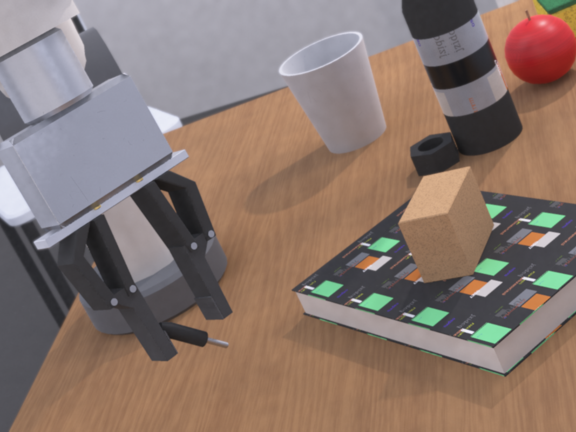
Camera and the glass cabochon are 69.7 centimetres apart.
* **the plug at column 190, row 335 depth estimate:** 82.9 centimetres
